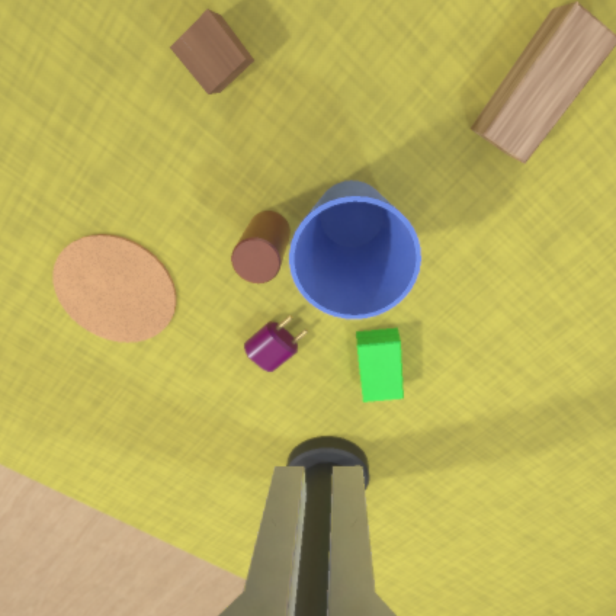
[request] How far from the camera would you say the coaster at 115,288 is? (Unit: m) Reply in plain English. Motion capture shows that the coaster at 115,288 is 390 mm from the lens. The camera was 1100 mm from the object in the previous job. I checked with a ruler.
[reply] The stated value is 0.39 meters.
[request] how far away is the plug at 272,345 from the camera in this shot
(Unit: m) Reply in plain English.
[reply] That's 0.381 meters.
